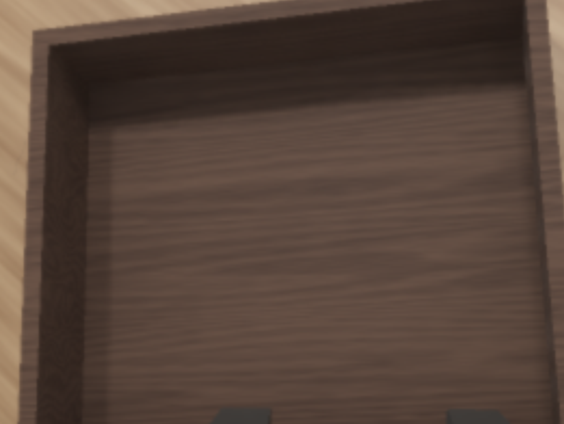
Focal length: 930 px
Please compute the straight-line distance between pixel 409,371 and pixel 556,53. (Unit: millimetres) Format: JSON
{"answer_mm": 105}
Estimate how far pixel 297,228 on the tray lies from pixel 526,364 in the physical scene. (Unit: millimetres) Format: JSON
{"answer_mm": 78}
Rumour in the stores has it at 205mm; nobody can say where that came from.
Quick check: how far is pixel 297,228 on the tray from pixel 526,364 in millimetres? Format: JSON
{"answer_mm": 78}
